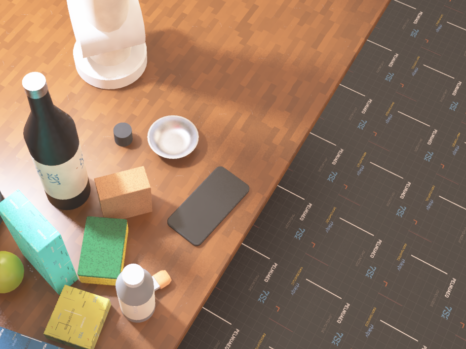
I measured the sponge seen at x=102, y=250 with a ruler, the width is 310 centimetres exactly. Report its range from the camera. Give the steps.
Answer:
310 centimetres can't be right, so I'll go by the picture.
Physical span ≈ 6.9 cm
Edges: (81, 248), (125, 253)
Apparent span = √((125 − 81)² + (253 − 248)²) = 44 px
Focal length ≈ 620 px
Distance = focal length × physical span ÷ apparent span = 620 × 6.9 ÷ 44 = 97.2 cm
